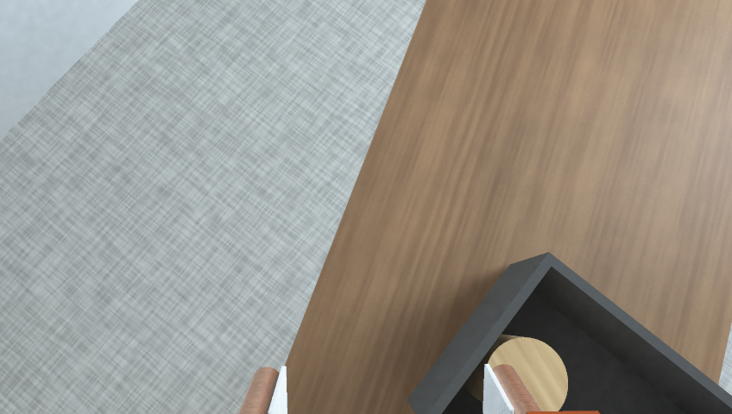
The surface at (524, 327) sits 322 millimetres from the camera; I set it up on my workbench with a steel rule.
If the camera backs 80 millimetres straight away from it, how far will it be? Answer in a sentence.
Going by the figure you gave, it's 402 millimetres.

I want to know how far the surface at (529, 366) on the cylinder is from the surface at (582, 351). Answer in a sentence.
A string stretched from the surface at (529, 366) on the cylinder to the surface at (582, 351) would measure 80 millimetres.

